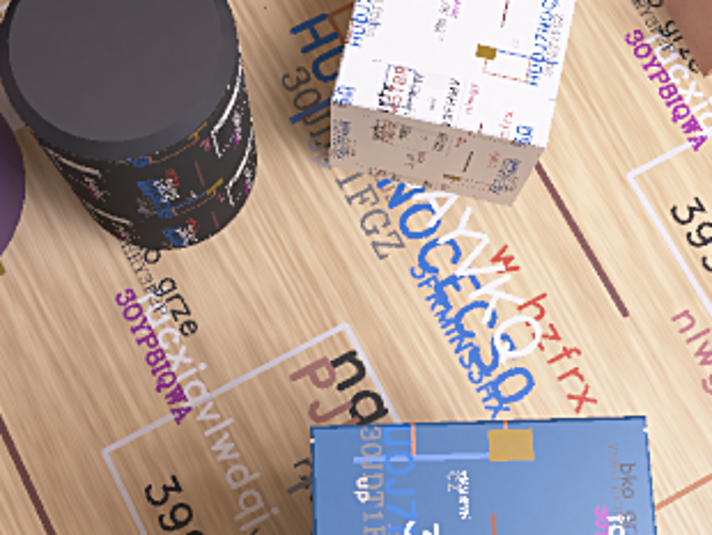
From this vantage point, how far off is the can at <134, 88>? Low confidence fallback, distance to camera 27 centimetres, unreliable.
Around 34.3 centimetres.
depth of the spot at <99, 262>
About 45.7 centimetres.
